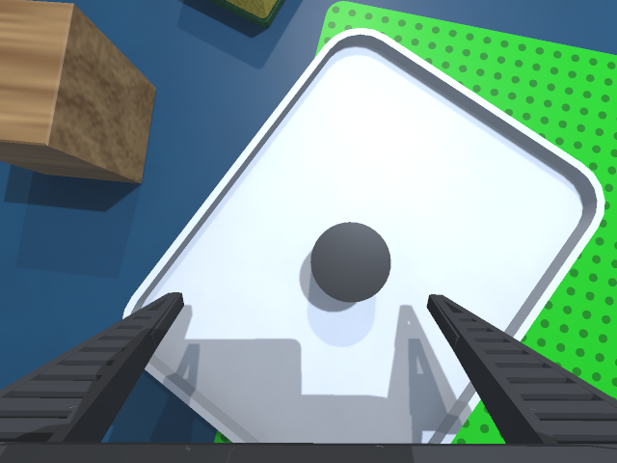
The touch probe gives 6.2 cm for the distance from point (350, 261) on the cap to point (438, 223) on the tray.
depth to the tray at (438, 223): 15.5 cm
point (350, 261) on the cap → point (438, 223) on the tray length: 6.2 cm
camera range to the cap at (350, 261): 12.7 cm
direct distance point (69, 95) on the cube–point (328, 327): 15.6 cm
